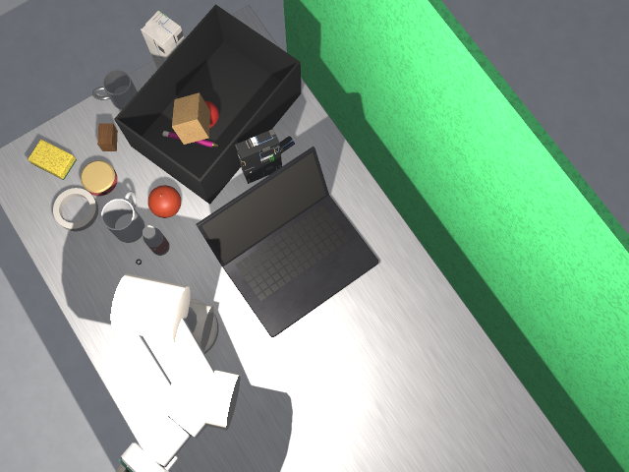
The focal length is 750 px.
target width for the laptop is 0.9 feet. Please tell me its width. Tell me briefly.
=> 1 foot, roughly.
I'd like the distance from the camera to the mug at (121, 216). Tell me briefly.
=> Looks like 6.1 feet.
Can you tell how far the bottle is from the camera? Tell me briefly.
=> Close to 5.7 feet.
